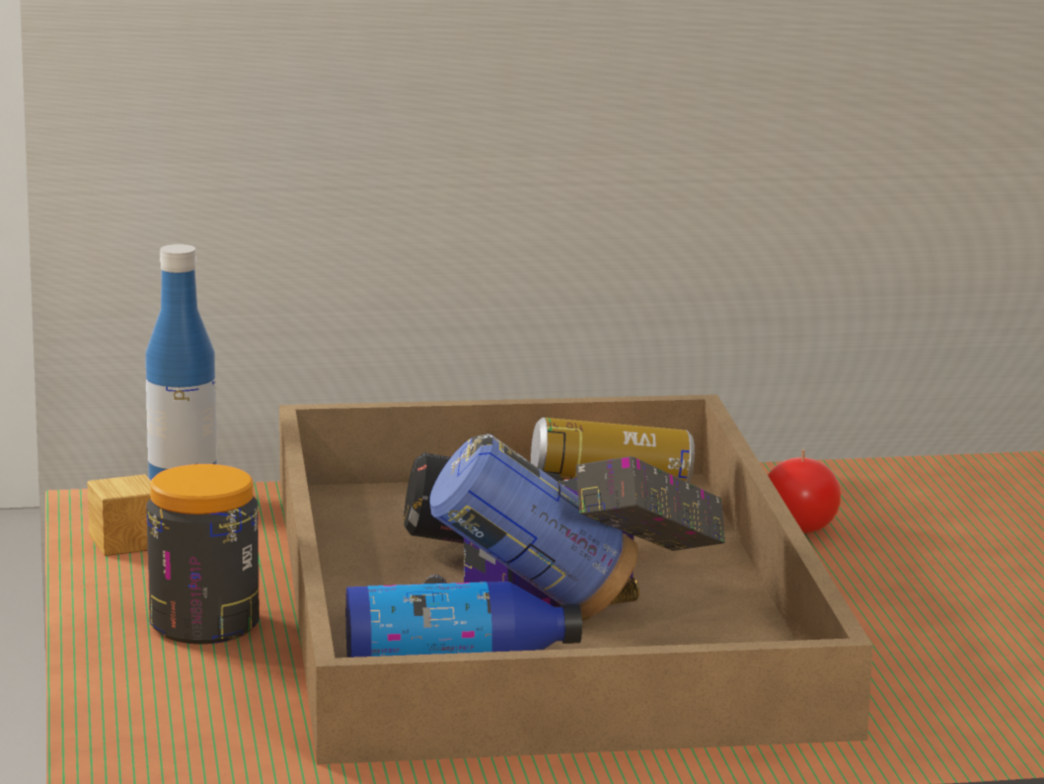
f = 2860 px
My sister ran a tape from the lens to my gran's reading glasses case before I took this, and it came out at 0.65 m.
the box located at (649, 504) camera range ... 2.14 m
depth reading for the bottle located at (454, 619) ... 2.14 m
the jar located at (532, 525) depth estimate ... 2.15 m
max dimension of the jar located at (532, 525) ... 0.16 m
